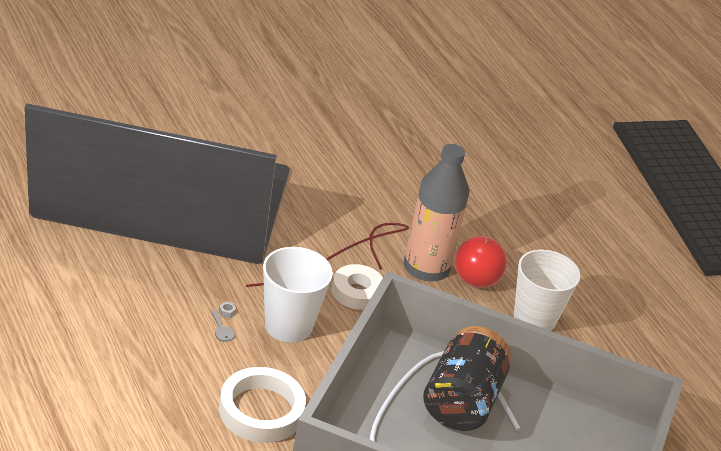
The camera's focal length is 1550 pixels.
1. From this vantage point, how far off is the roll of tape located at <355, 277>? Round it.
2.1 metres.
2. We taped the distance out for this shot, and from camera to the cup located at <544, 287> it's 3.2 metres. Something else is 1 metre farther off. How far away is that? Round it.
4.2 metres.
